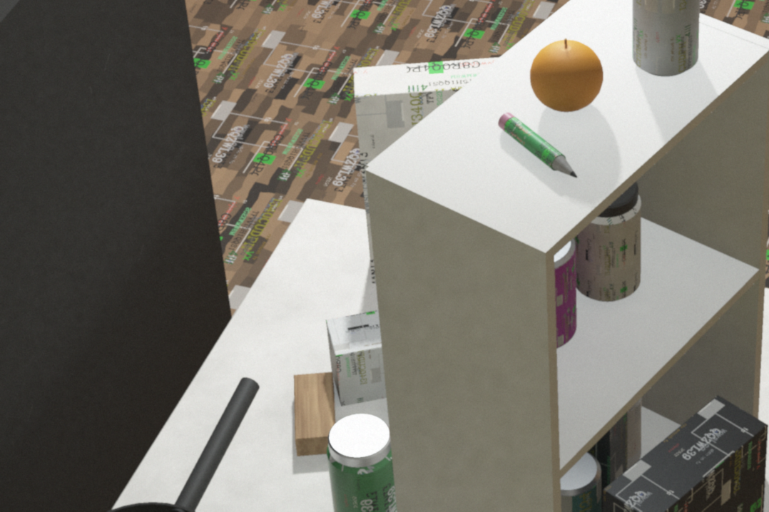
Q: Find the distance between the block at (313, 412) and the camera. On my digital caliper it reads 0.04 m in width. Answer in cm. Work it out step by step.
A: Actual size ≈ 4.0 cm, as given
Edges: (295, 414), (335, 413)
Size in pixels = √((335 − 295)² + (414 − 413)²) = 40 px
Focal length ≈ 2330 px
Depth = focal length × actual size / size in pixels = 2330 × 4.0 / 40 = 233.0 cm
